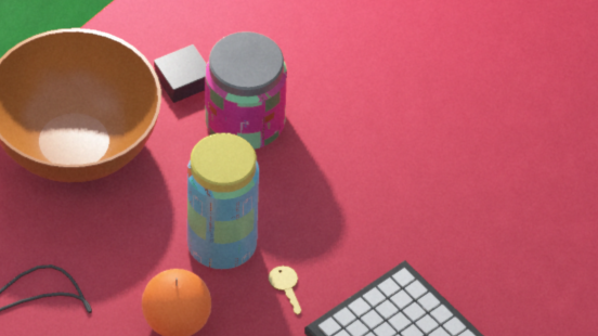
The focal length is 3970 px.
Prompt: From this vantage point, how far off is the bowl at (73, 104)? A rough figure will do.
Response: 4 m

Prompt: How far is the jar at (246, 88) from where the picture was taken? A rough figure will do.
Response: 3.9 m

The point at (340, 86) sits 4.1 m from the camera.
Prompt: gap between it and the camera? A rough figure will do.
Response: 4.1 m

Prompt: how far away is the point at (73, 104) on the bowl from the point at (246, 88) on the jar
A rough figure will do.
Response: 0.2 m

